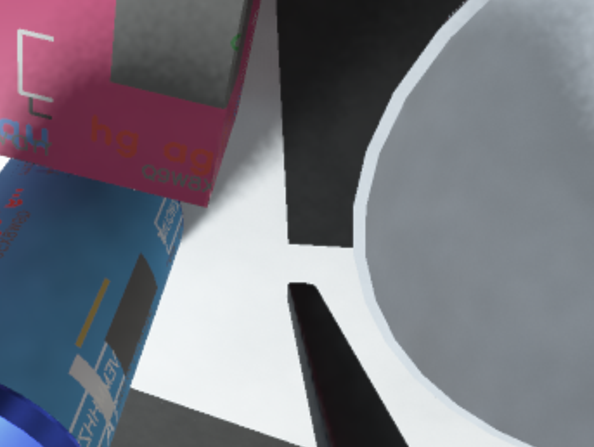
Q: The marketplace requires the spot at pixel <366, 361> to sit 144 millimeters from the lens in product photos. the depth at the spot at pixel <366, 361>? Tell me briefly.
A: 303 millimeters, roughly.
